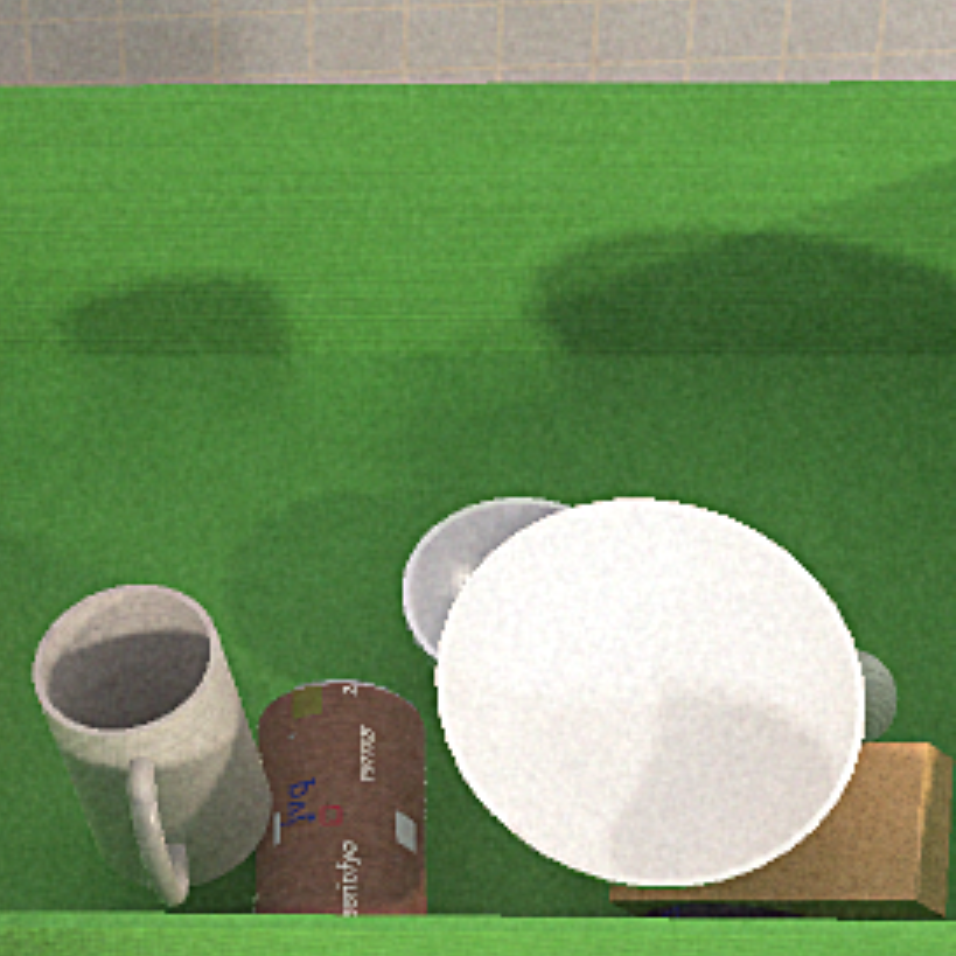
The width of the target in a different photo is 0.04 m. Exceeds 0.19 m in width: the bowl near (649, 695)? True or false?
False.
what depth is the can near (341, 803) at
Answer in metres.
2
